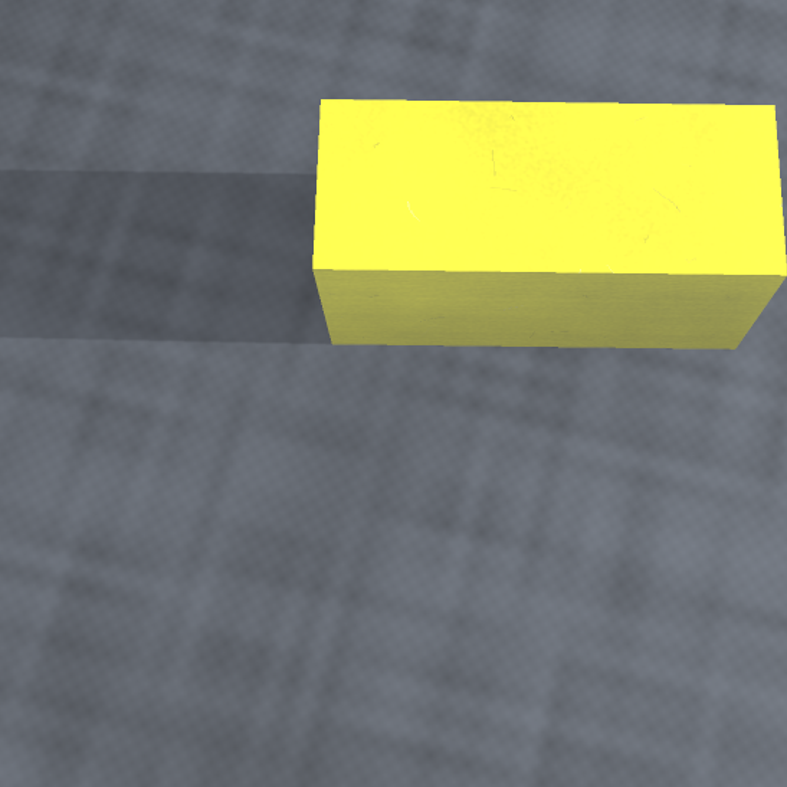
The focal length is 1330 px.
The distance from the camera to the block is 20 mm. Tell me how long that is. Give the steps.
20 mm can't be right, so I'll go by the picture.
Distance from the camera ≈ 19.5 cm
Opposite edges: (316, 221), (783, 227)
Size in the image = √((783 - 316)² + (227 - 221)²) = 467 px
True size = distance from the camera · size in the image / focal length = 19.5 · 467 / 1330 = 6.8 cm
